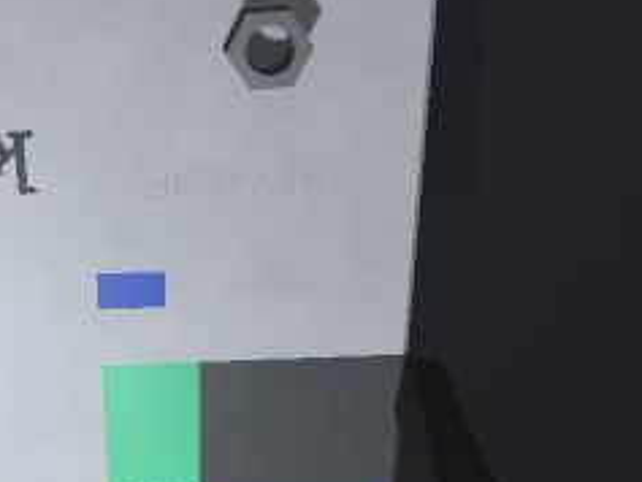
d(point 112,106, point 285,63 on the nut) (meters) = 0.047
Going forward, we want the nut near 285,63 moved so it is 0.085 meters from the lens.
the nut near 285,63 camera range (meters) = 0.21
